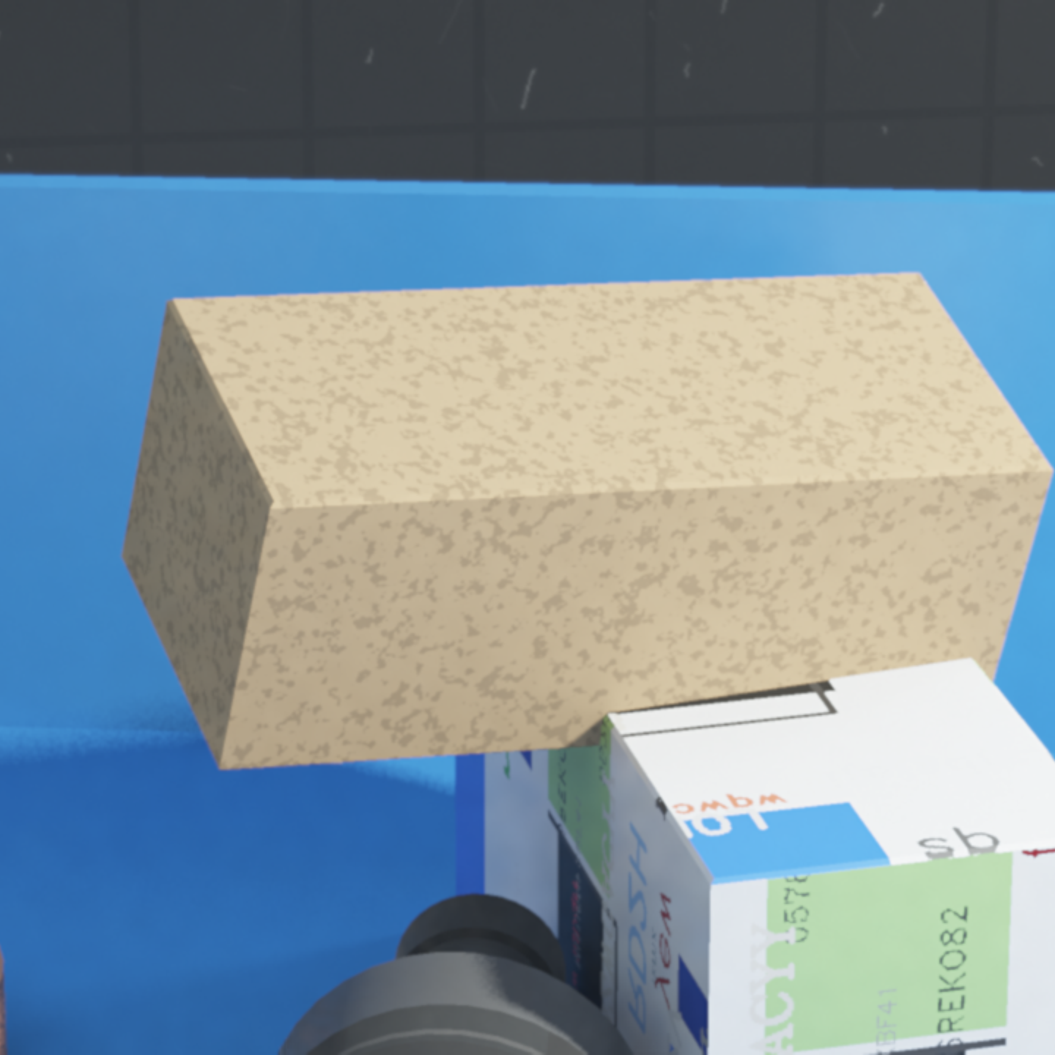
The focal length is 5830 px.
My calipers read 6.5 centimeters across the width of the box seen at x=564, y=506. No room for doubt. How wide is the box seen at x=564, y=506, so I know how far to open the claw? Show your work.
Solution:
Real span = 6.5 cm (from the question)
There's nothing to calculate: the width is 6.5 cm.
